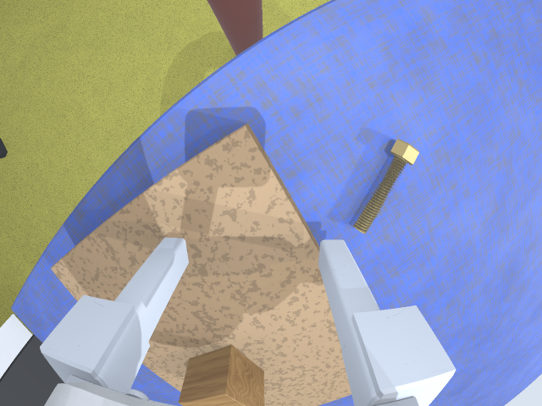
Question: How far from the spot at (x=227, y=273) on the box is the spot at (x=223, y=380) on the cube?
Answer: ~74 mm

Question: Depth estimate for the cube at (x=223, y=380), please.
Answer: ~135 mm

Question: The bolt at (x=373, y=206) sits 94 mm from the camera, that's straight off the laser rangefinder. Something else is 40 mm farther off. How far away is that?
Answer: 134 mm

